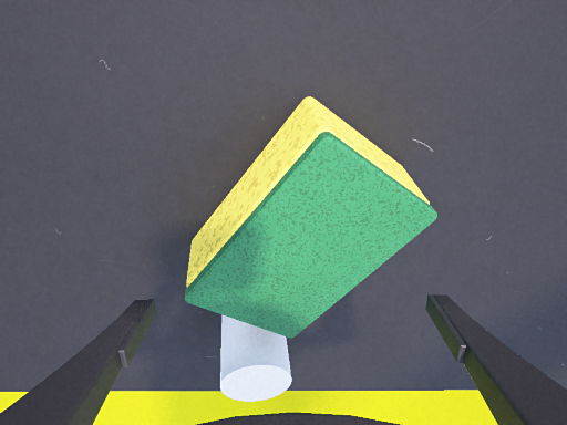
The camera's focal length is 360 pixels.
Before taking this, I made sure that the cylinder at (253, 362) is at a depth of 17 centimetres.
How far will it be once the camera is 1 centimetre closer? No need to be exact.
Going by the figure you gave, it's 16 centimetres.
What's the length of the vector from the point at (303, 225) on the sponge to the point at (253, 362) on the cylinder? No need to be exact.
8 centimetres
